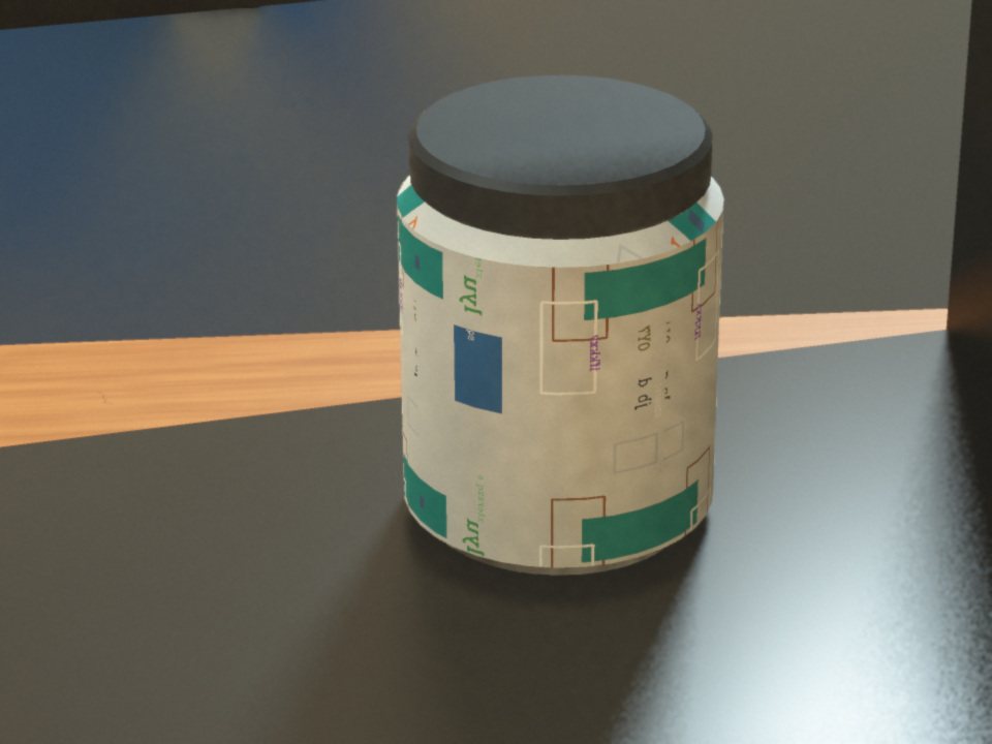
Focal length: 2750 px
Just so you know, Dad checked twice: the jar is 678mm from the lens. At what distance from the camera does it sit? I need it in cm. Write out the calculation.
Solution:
Depth ≈ 67.8 cm, as given
Answer: 67.8 cm
